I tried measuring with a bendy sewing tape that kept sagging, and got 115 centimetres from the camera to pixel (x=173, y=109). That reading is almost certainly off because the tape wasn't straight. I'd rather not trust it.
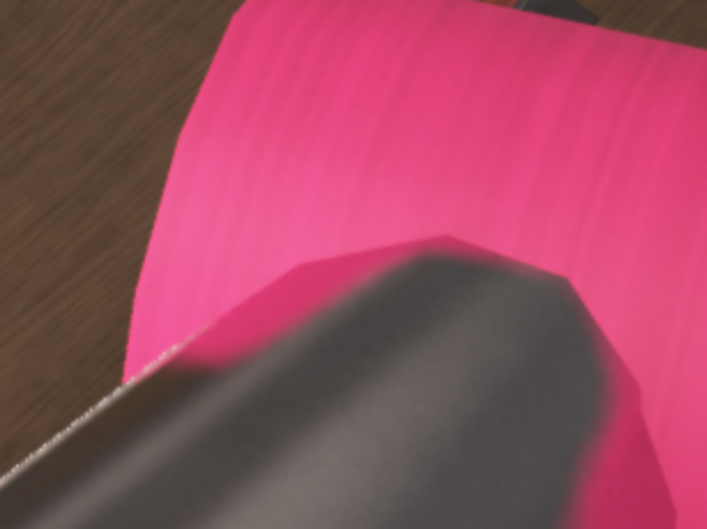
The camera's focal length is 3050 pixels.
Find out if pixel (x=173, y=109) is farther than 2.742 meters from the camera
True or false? False
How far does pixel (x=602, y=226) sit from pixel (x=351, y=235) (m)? approx 0.037 meters
